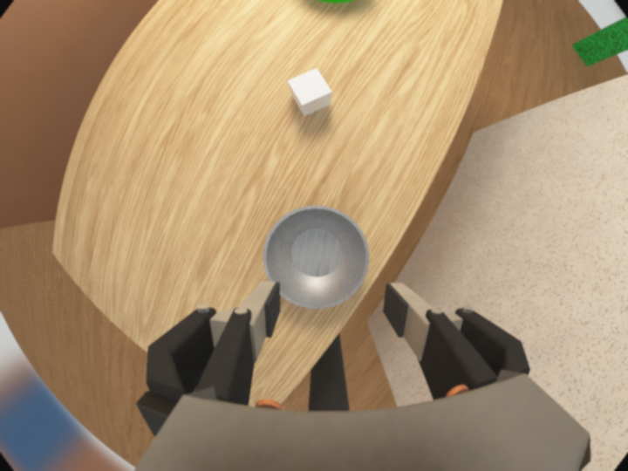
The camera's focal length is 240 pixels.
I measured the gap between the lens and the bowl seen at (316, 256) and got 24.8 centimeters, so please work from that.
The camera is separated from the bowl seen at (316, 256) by 24.8 centimeters.
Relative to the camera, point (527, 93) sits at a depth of 79.9 centimeters.
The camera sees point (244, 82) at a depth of 22.7 centimeters.
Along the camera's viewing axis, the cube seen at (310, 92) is 19.8 centimeters out.
